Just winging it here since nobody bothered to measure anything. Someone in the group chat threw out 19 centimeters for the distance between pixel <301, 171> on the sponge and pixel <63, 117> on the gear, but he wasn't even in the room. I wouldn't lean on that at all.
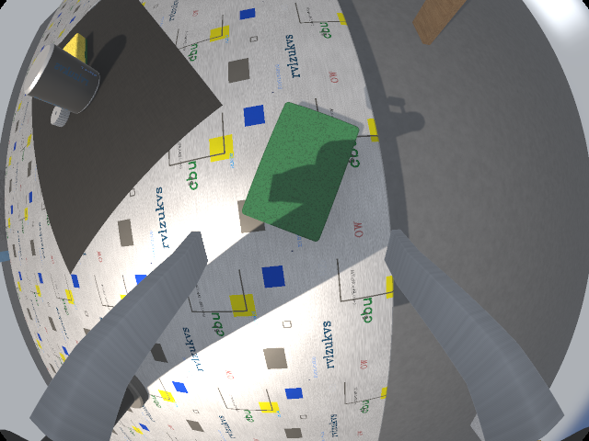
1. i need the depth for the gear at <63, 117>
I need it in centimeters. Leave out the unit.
19.4
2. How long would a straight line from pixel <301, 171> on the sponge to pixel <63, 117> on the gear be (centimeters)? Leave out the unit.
39.5
